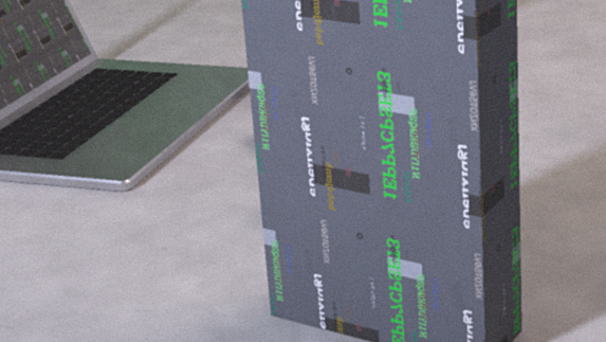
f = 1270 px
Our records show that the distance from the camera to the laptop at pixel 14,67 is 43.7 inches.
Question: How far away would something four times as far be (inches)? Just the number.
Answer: 174.8

